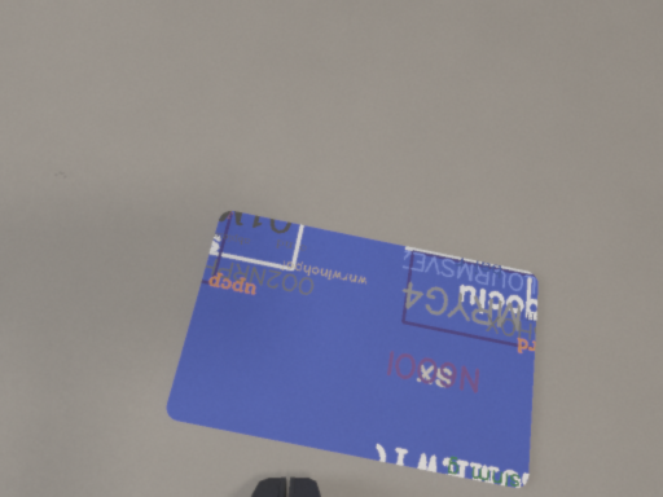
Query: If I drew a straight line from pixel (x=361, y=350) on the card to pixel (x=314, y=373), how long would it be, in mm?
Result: The vector from pixel (x=361, y=350) on the card to pixel (x=314, y=373) has a length of 13 mm.
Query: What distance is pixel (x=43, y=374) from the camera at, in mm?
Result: The camera sees pixel (x=43, y=374) at a depth of 129 mm.
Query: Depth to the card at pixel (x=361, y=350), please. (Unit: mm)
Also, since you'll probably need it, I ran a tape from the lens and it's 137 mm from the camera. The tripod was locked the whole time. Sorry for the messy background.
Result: Relative to the camera, the card at pixel (x=361, y=350) sits at a depth of 137 mm.
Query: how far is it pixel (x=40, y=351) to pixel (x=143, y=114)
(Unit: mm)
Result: The Euclidean distance from pixel (x=40, y=351) to pixel (x=143, y=114) measures 68 mm.
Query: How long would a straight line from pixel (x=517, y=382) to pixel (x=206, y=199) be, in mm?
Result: Measured in 3D, the distance from pixel (x=517, y=382) to pixel (x=206, y=199) is 93 mm.
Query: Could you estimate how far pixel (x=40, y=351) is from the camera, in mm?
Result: Relative to the camera, pixel (x=40, y=351) sits at a depth of 131 mm.
